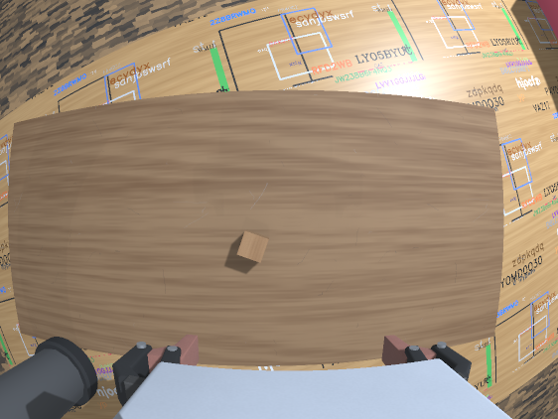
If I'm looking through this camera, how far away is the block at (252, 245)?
Close to 0.26 meters.

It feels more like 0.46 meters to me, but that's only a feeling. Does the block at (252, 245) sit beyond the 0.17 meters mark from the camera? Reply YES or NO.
YES

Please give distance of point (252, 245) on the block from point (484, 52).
approx 0.37 meters

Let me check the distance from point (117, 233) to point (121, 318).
The distance is about 0.09 meters.

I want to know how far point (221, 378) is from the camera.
Looks like 0.07 meters.

